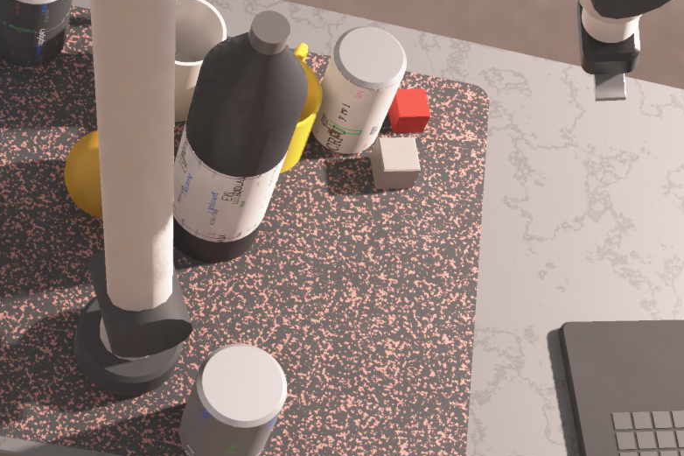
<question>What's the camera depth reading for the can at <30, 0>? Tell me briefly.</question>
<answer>Roughly 1.74 metres.</answer>
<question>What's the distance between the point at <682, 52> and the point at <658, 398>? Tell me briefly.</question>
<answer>It comes to 0.53 metres.</answer>
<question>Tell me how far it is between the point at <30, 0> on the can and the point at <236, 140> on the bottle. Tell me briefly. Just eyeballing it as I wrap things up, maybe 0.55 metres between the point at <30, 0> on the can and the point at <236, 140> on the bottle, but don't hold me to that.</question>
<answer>approx 0.27 metres</answer>
